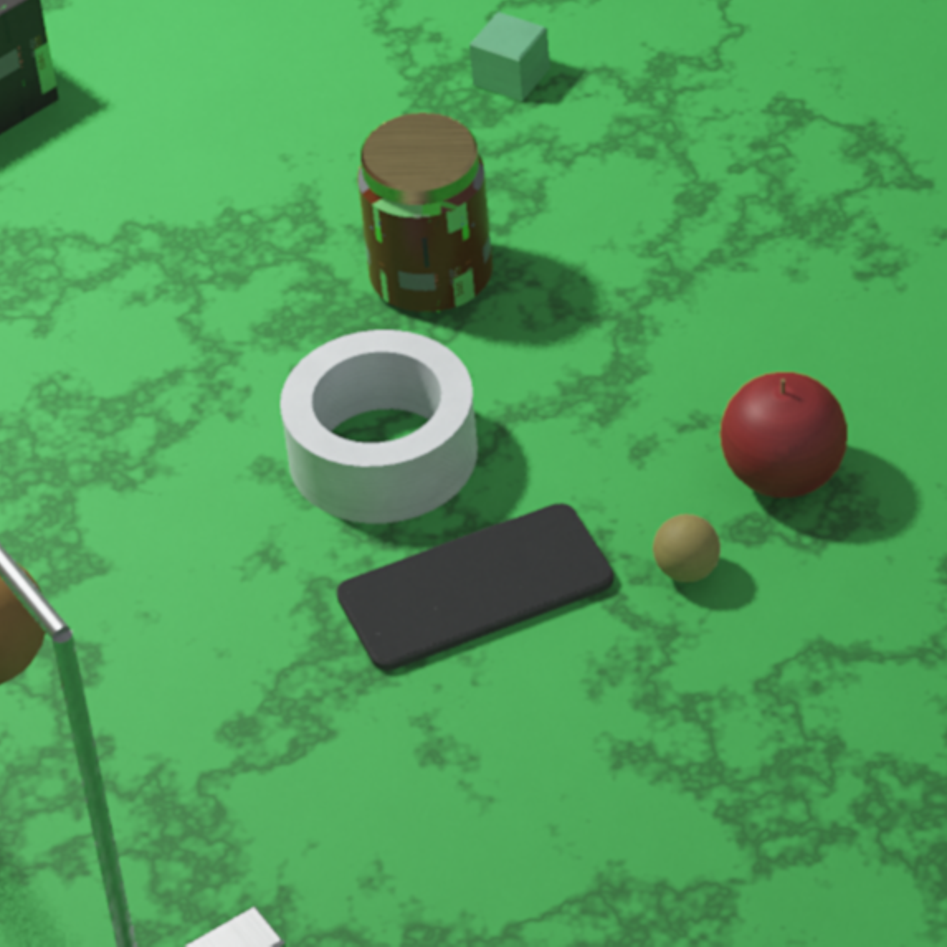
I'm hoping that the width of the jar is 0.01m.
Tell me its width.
Approximately 0.08m
